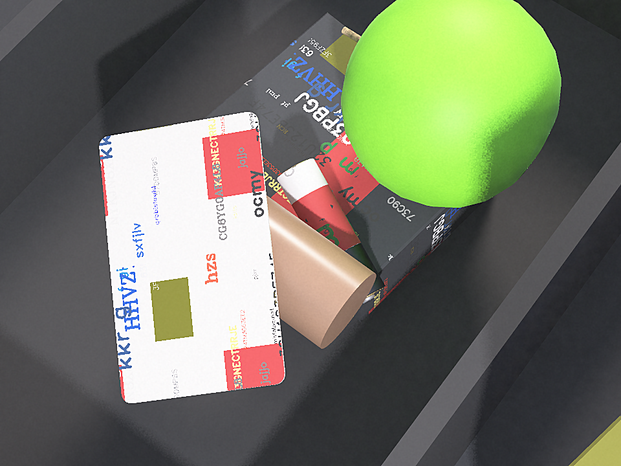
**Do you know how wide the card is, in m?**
0.054 m.

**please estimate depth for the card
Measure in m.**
0.428 m.

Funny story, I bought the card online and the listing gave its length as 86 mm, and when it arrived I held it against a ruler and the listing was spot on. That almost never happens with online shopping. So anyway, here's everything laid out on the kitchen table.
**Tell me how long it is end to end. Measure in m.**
0.086 m.

